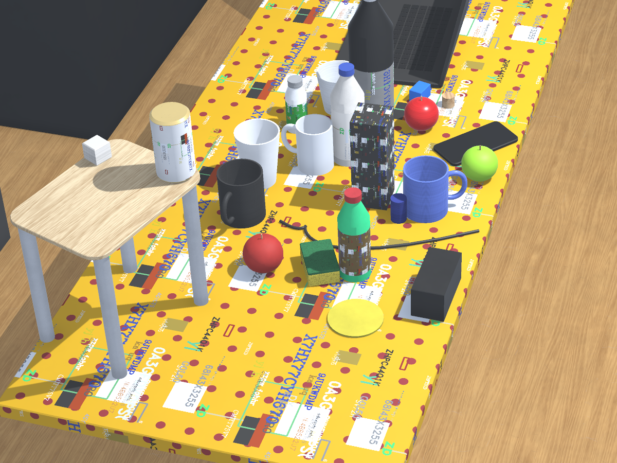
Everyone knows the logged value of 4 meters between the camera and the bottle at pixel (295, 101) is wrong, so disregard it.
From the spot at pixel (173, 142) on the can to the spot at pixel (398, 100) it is 0.83 meters.
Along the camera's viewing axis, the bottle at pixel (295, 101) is 3.08 meters out.
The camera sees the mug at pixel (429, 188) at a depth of 2.84 meters.
